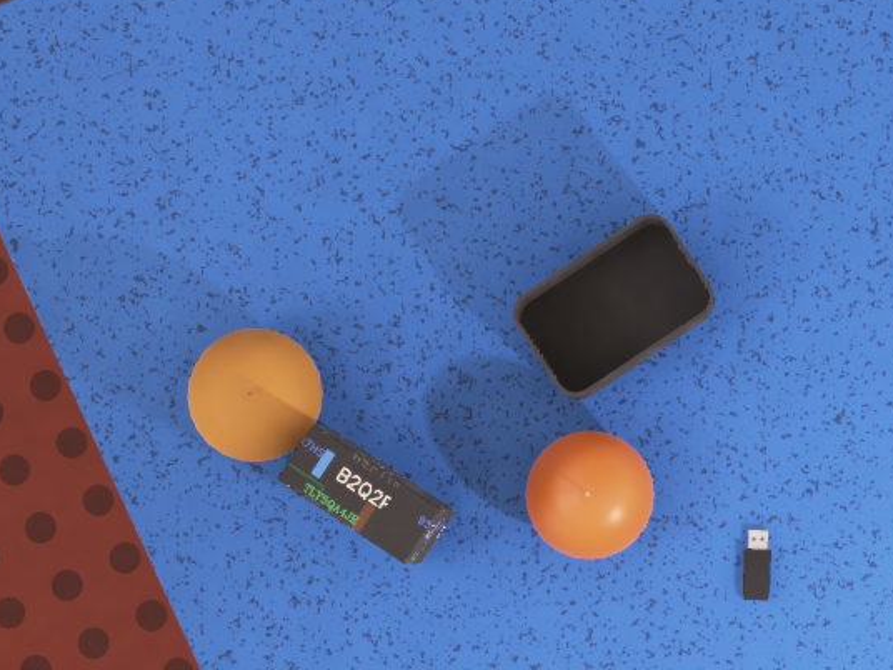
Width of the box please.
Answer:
The span of the box from edge to edge is 0.04 m.
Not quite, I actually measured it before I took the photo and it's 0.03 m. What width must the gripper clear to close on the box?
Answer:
The box has a width of 0.03 m.
